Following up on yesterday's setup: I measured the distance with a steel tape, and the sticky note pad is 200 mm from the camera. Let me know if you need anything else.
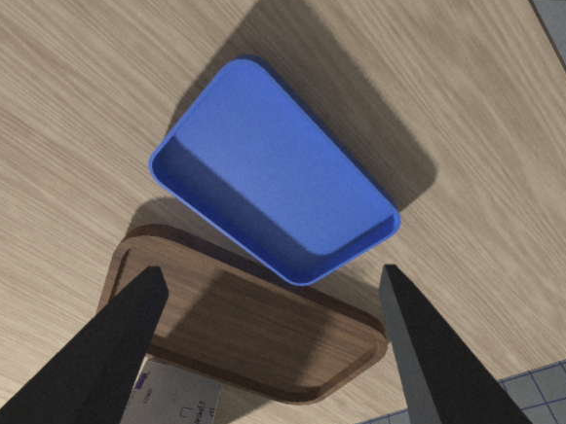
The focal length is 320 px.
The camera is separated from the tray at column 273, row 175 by 177 mm.
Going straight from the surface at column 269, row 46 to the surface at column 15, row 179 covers 179 mm.
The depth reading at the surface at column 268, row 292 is 234 mm.
